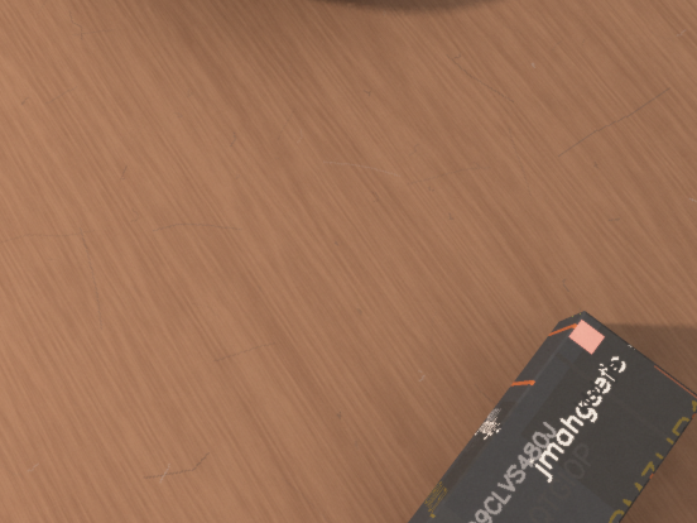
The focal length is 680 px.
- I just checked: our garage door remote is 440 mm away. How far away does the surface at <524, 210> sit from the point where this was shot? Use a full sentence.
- The z-distance from the camera to the surface at <524, 210> is 257 mm.
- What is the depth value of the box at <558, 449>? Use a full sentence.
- Seen from the camera, the box at <558, 449> lies at a depth of 207 mm.
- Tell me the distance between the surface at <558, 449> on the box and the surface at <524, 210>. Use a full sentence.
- The Euclidean distance from the surface at <558, 449> on the box to the surface at <524, 210> measures 90 mm.
